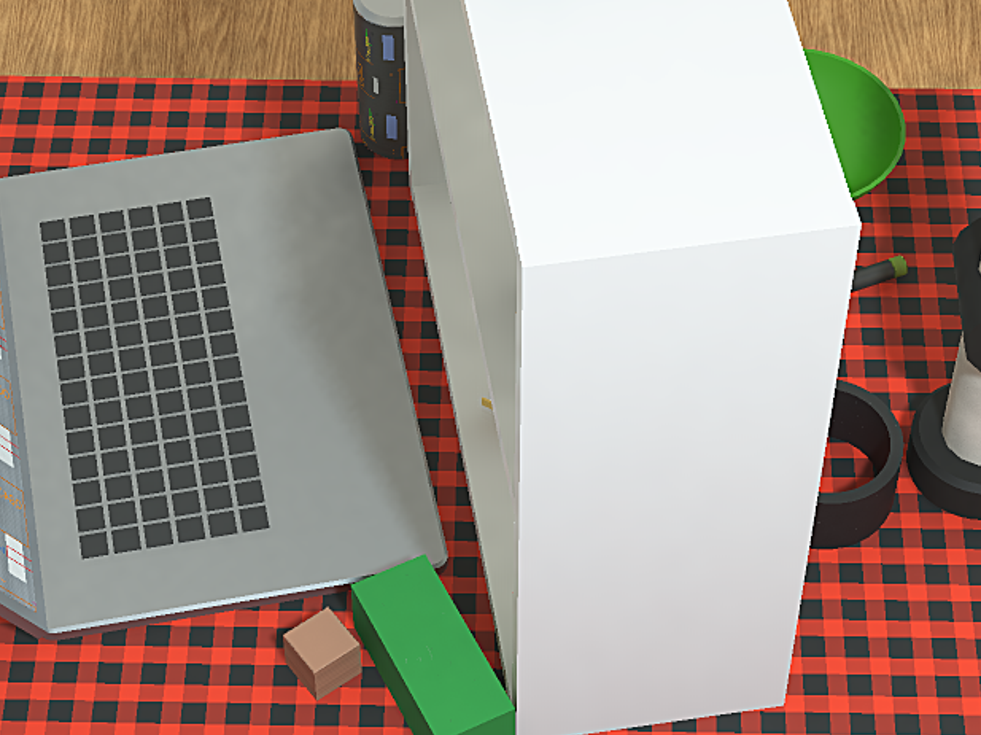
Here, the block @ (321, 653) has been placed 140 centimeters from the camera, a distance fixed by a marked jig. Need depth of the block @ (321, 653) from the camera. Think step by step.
Depth = 140.0 cm (your figure)
No estimate is needed, so the answer is 140.0 cm.
